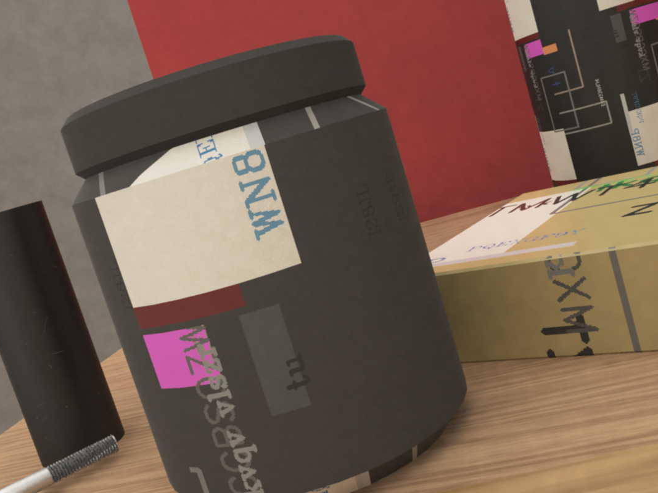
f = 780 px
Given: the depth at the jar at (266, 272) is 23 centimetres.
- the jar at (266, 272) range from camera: 23 centimetres
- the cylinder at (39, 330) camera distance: 35.3 centimetres
